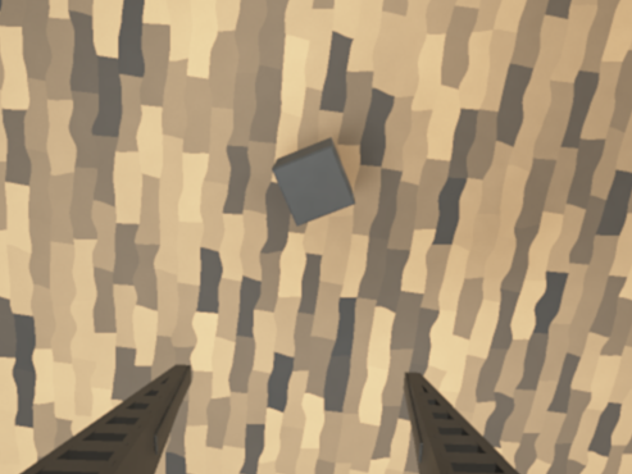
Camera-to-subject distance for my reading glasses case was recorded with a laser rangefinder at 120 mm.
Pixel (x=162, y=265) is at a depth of 217 mm.
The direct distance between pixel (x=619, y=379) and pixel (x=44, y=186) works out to 269 mm.
